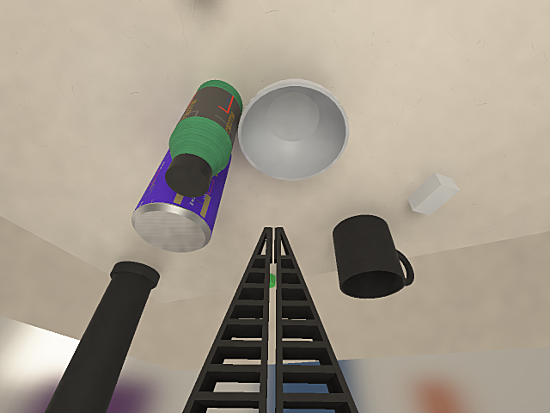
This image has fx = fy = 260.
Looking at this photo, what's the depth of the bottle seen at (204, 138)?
184mm
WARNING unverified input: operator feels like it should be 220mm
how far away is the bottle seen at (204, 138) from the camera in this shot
184mm
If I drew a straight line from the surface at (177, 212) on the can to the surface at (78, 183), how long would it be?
247mm
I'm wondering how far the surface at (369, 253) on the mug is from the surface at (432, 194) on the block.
103mm
